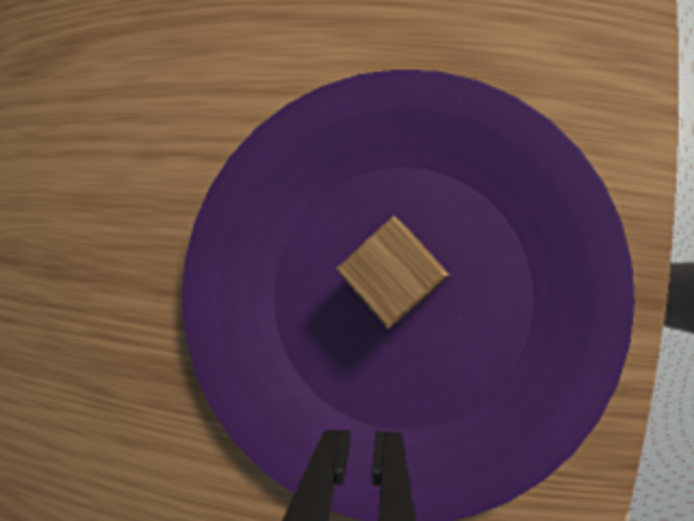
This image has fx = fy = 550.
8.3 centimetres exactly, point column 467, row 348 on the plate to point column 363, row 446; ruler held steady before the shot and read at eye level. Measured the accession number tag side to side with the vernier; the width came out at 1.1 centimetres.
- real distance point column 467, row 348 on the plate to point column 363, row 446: 8.3 centimetres
